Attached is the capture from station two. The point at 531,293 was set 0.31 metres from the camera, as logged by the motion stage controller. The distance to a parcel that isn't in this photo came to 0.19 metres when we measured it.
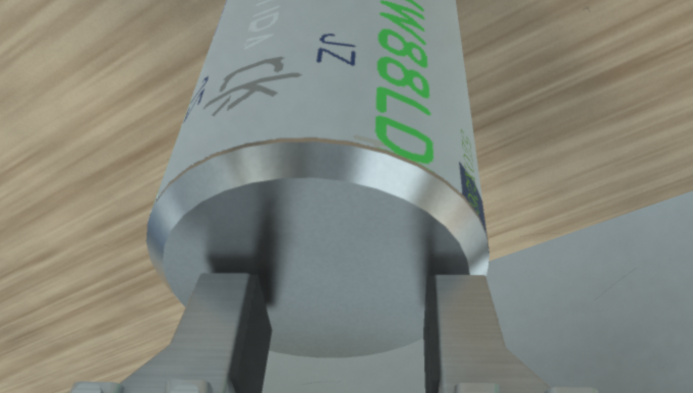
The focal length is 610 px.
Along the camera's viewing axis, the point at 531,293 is 0.31 metres out.
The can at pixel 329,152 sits 0.09 metres from the camera.
